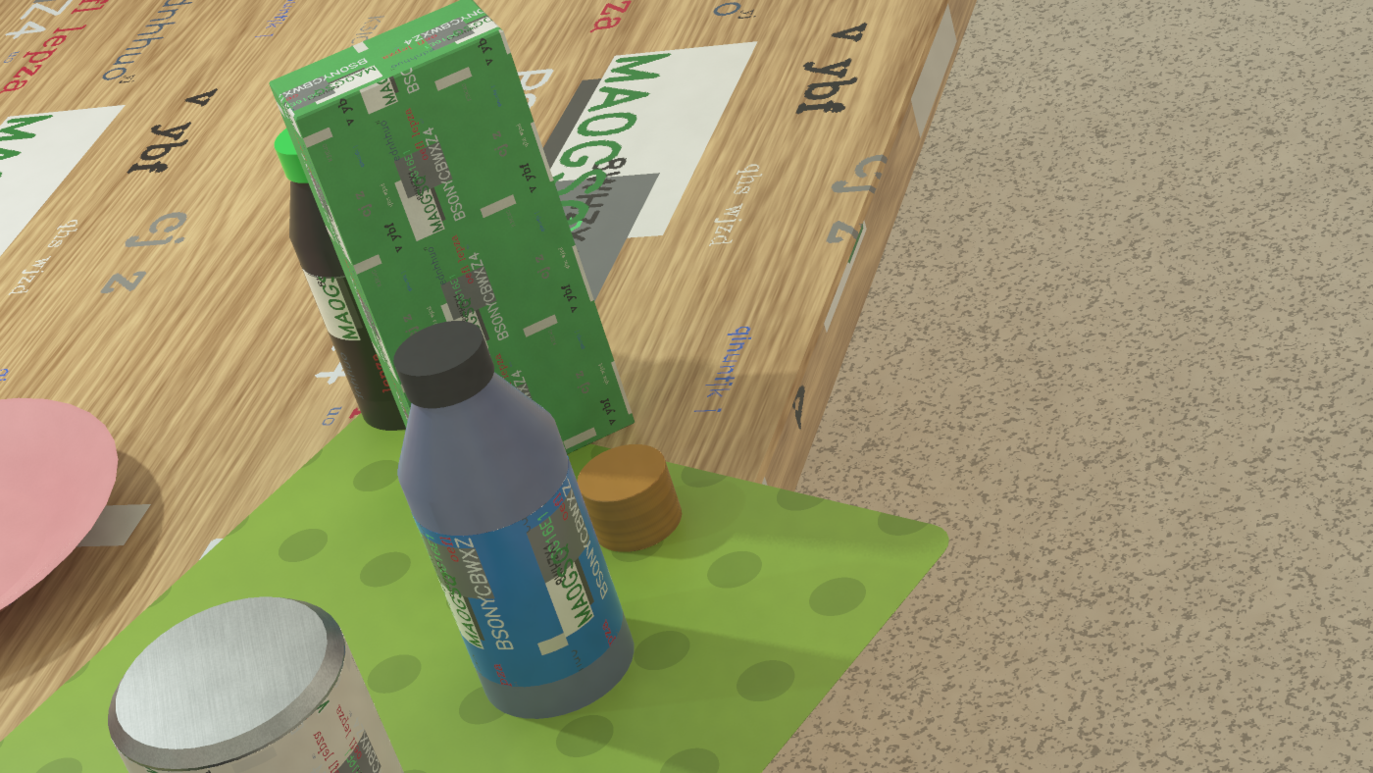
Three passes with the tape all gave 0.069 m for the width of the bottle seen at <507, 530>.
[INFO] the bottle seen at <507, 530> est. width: 0.069 m
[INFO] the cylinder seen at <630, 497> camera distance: 1.192 m
